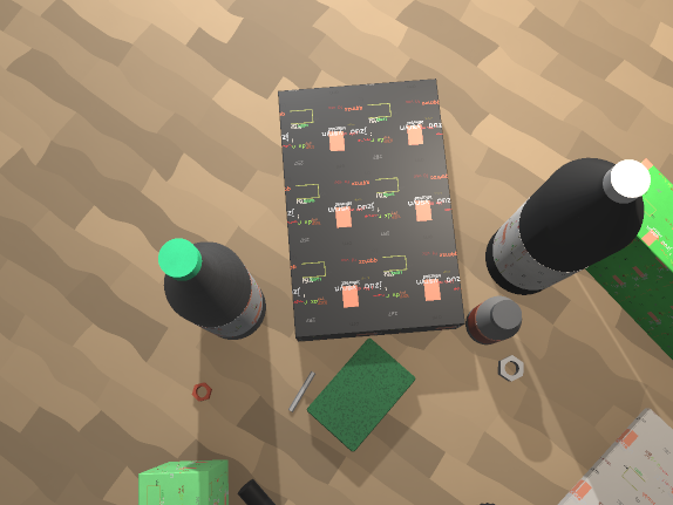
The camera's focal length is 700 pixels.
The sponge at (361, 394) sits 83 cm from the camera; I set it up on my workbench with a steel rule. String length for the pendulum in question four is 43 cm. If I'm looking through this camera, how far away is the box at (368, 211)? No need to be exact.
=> 84 cm
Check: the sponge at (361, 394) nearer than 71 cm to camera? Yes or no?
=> no
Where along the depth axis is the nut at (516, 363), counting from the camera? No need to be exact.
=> 86 cm
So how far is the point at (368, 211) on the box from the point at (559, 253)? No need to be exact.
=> 25 cm
